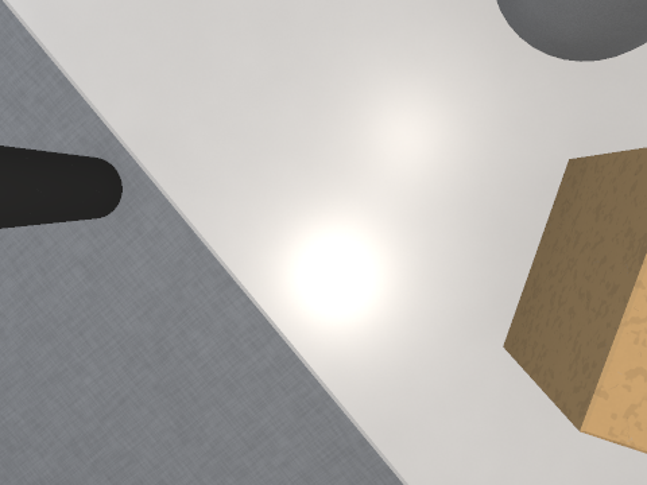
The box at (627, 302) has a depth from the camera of 14.8 centimetres.
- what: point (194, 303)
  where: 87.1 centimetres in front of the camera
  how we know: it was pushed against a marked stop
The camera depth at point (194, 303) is 87.1 centimetres.
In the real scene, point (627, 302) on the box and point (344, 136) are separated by 11.6 centimetres, point to point.
